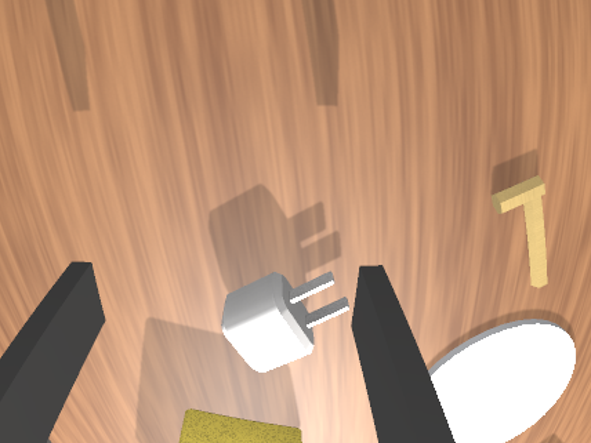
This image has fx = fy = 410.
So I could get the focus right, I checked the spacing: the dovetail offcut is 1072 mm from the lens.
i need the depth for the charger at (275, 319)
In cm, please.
13.2 centimeters.
